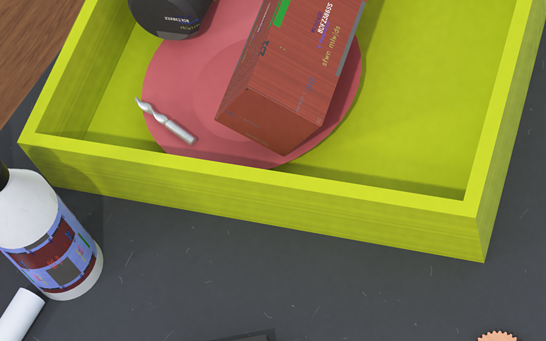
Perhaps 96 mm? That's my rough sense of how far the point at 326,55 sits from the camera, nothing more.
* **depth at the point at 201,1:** 1005 mm
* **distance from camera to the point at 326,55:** 907 mm
